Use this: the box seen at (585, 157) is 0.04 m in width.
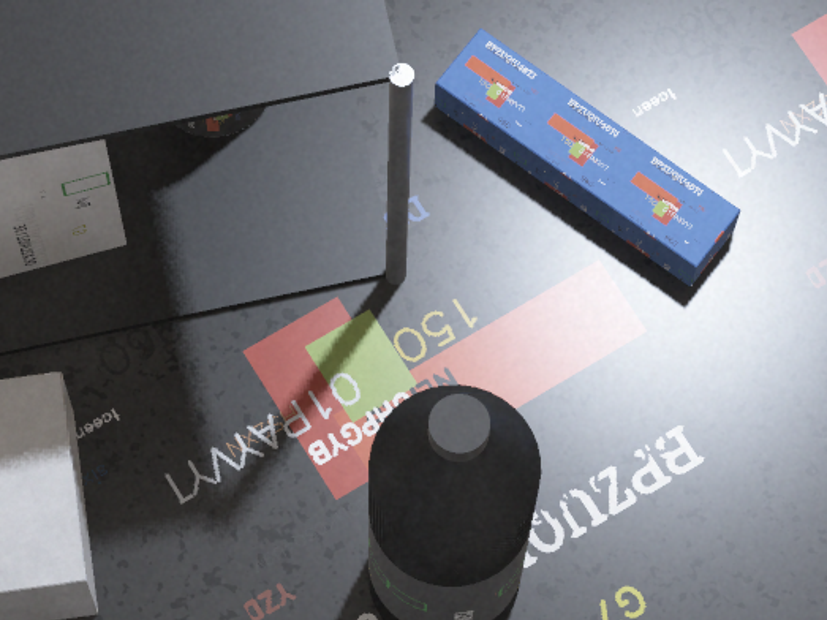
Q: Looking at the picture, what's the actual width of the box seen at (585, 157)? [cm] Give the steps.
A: True size ≈ 4.0 cm (given)
There's nothing to calculate: the width is 4.0 cm.
